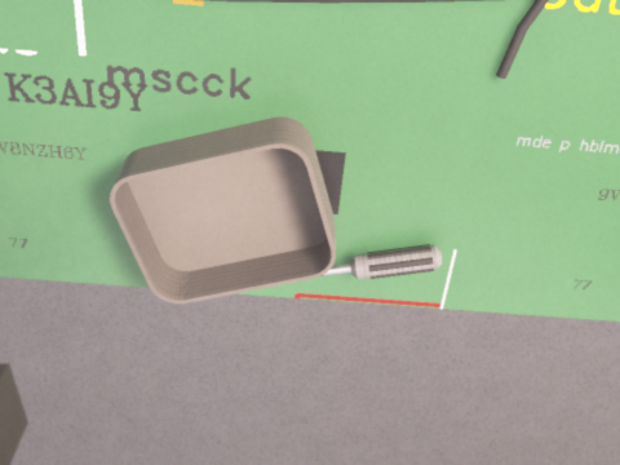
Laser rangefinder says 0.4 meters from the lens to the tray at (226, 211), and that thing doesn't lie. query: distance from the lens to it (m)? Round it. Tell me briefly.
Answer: The distance from the camera to the tray at (226, 211) is 0.4 meters.
